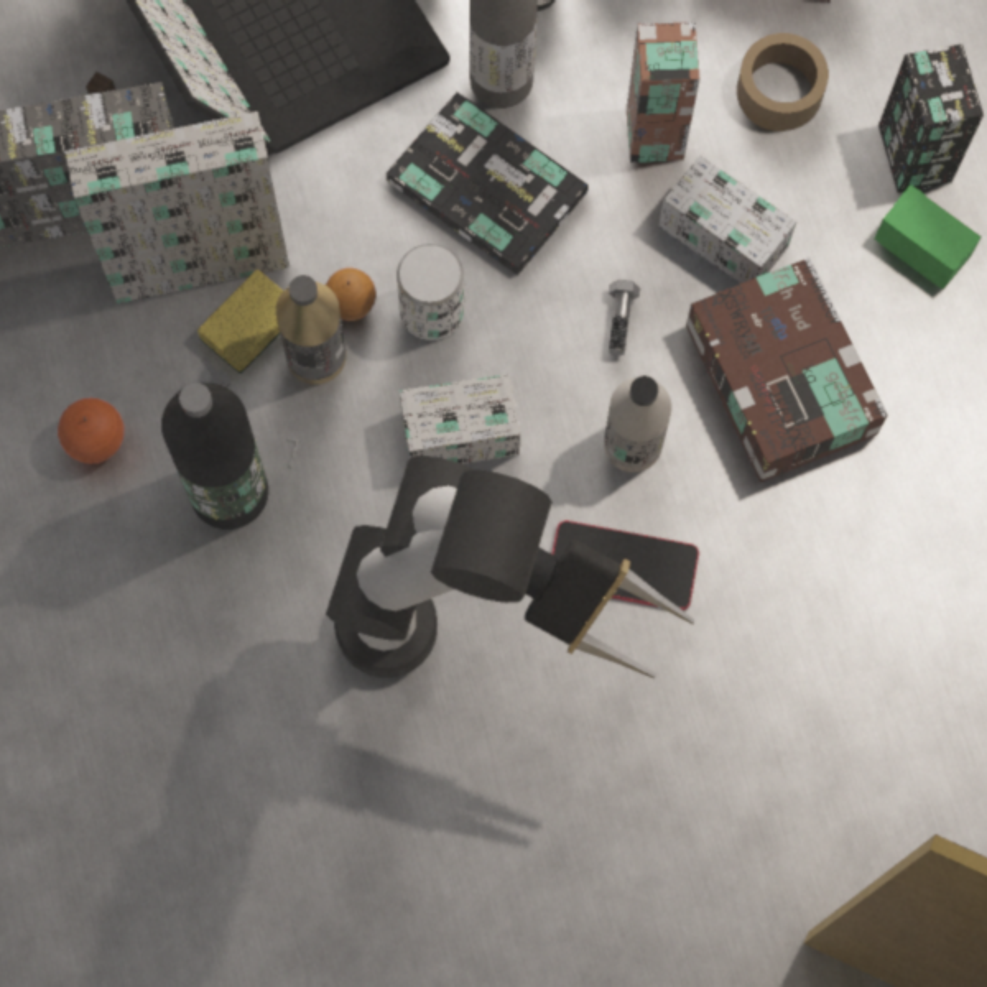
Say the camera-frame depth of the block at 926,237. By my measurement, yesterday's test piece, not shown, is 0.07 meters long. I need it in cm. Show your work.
True size ≈ 10.1 cm
Opposite edges: (890, 210), (963, 264)
Apparent size = √((963 - 890)² + (264 - 210)²) = 91 px
Focal length ≈ 2230 px
Depth = focal length × true size / apparent size = 2230 × 10.1 / 91 = 247.5 cm
